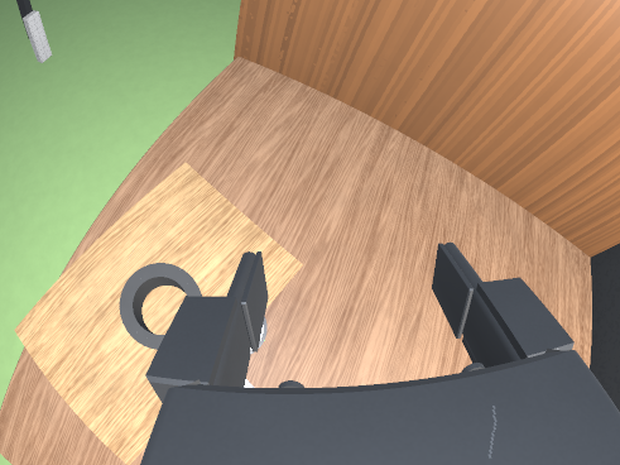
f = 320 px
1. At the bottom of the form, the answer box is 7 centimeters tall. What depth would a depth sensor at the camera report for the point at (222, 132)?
55.8 centimeters
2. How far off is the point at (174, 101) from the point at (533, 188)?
155.7 centimeters
